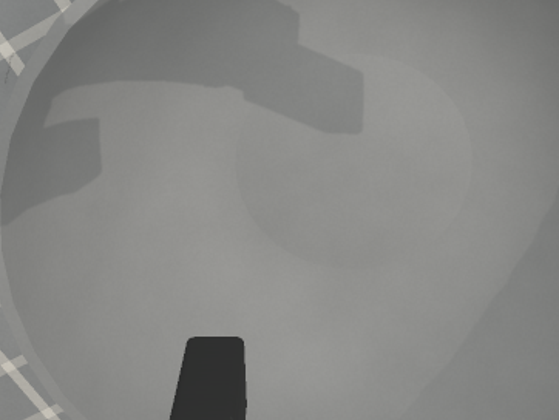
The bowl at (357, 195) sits 24.3 cm from the camera.
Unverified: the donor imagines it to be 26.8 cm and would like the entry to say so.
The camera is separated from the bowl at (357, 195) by 24.3 cm.
